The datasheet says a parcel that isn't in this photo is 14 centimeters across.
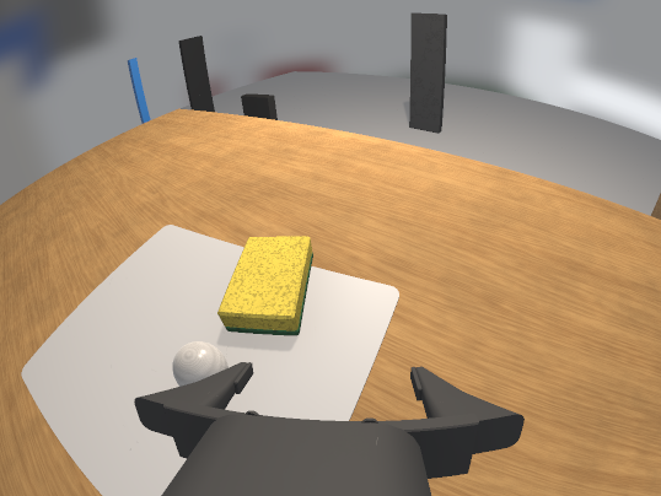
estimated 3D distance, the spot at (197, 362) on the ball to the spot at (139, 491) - 10.8 centimeters.
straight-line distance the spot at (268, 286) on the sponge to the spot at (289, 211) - 14.8 centimeters.
